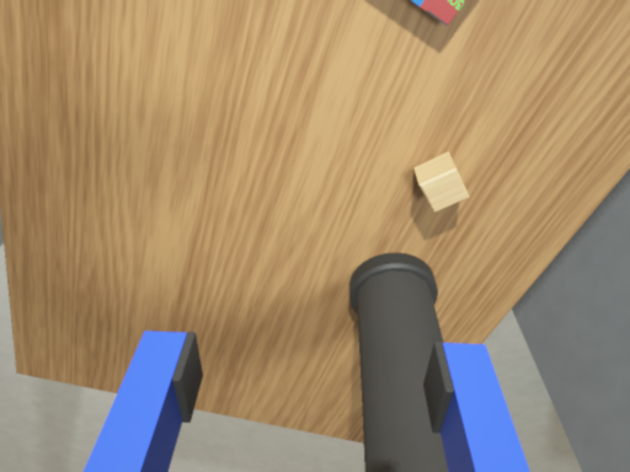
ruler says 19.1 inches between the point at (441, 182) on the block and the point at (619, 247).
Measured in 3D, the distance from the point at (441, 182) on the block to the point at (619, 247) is 19.1 inches.
